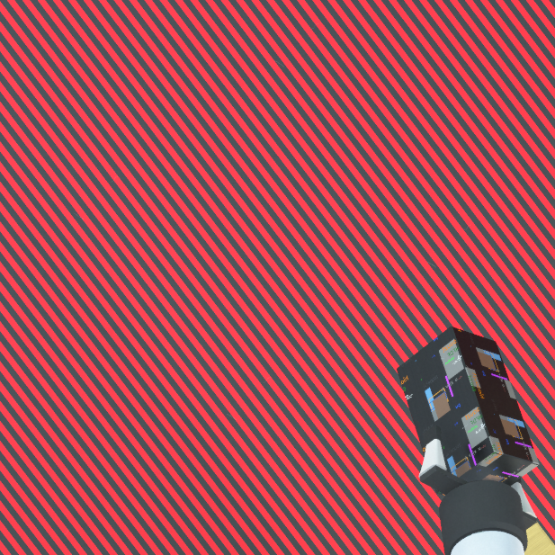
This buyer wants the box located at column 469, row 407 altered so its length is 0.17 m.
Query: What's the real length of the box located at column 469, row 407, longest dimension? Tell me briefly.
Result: I'd put the box located at column 469, row 407 at 0.14 m.
